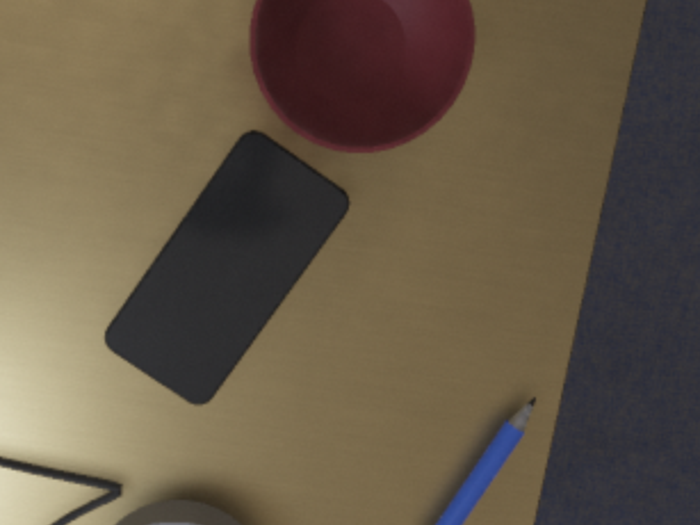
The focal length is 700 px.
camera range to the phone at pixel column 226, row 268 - 0.404 m
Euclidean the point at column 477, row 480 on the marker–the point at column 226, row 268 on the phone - 0.2 m
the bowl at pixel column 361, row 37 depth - 0.393 m
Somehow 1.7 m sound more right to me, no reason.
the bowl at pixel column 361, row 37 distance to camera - 0.393 m
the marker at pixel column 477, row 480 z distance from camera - 0.452 m
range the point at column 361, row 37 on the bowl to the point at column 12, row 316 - 0.262 m
